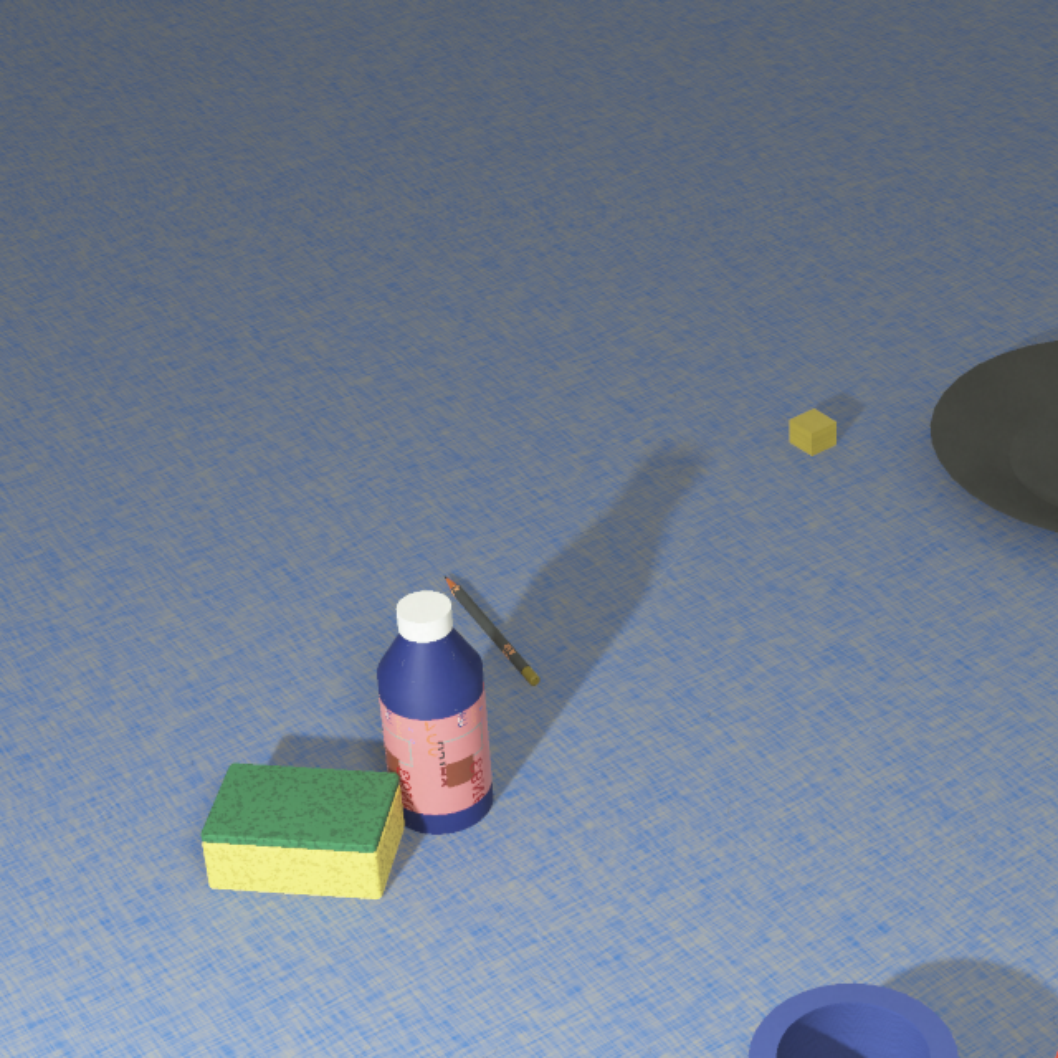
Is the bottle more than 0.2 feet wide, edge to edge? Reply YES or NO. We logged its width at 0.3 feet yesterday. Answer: YES
